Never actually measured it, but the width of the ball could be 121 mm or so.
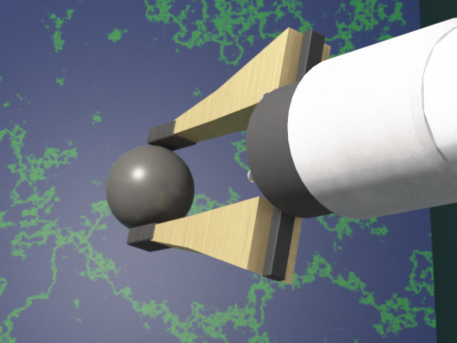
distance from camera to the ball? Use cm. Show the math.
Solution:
Physical size ≈ 4.2 cm
Edge pixels: (106, 192), (192, 178)
Size in pixels = √((192 − 106)² + (192 − 178)²) = 87 px
Focal length ≈ 1470 px
Depth = focal length × physical size ÷ size in pixels = 1470 × 4.2 ÷ 87 = 71.0 cm
